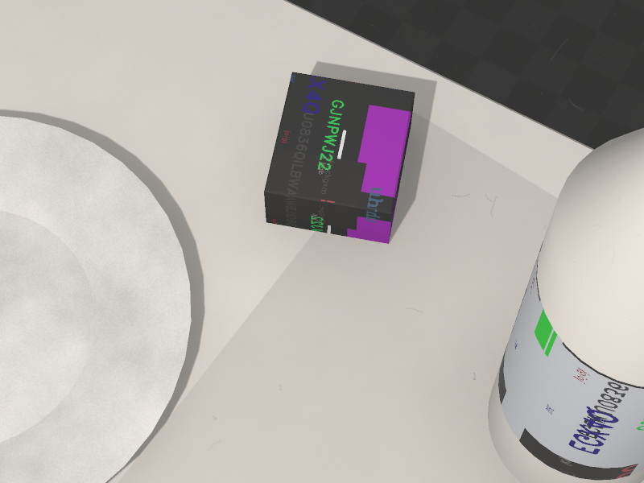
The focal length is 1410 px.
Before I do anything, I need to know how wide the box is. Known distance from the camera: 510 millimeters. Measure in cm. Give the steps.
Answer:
Distance ≈ 51.0 cm (as stated)
Opposite edges: (274, 145), (402, 168)
Size in pixels = √((402 − 274)² + (168 − 145)²) = 130 px
True size = distance × size in pixels ÷ focal length = 51.0 × 130 ÷ 1410 = 4.7 cm
